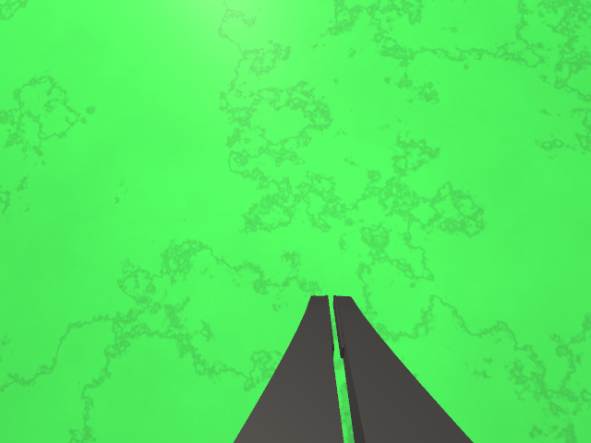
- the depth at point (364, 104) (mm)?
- Roughly 119 mm
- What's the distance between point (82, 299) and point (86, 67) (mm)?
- Roughly 127 mm
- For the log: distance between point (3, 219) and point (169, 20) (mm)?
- Roughly 141 mm
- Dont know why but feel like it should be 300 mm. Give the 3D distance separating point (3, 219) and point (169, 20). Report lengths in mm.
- Roughly 141 mm
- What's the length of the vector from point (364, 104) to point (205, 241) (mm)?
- Roughly 104 mm
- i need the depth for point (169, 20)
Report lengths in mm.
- Roughly 133 mm
